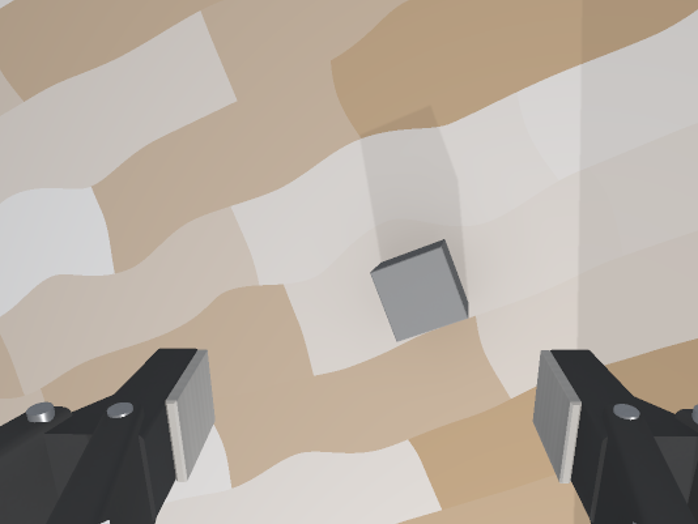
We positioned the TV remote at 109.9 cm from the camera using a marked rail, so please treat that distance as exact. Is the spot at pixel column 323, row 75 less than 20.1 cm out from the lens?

no

